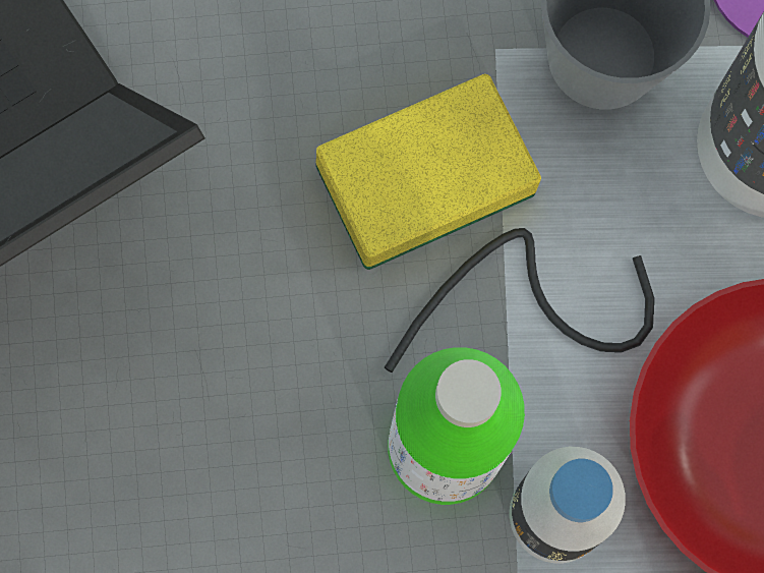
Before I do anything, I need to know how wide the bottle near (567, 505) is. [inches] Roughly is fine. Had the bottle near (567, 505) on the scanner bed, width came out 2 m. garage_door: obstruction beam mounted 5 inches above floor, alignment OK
I think there's been a mix-up: it looks like 2 inches, not 2 m.

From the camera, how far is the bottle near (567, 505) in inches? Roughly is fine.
39 inches

